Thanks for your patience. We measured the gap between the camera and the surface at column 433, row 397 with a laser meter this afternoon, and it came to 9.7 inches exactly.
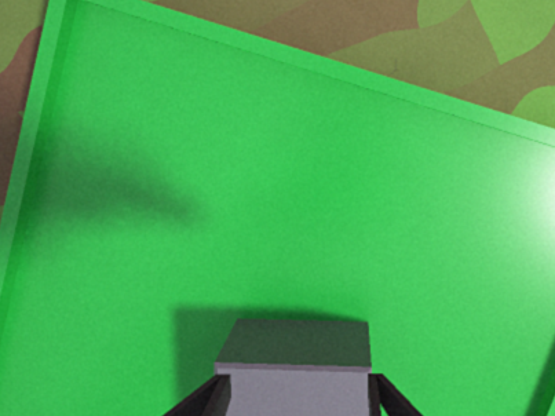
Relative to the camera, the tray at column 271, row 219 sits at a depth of 9.5 inches.
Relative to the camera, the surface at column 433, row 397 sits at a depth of 9.7 inches.
